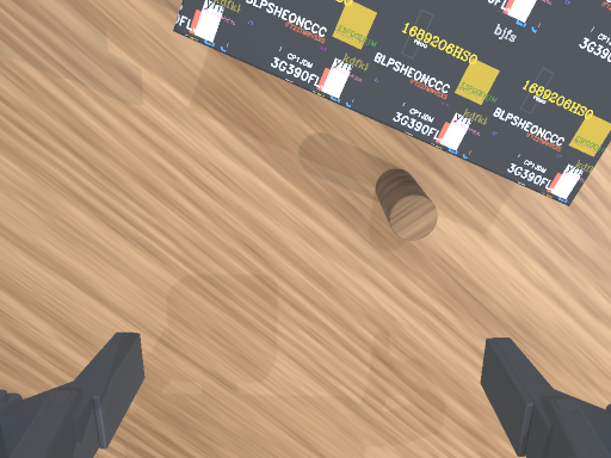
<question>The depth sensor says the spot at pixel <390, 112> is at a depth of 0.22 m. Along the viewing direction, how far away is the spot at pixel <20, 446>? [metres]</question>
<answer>0.12 m</answer>
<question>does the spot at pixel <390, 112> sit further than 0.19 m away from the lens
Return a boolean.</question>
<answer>True</answer>
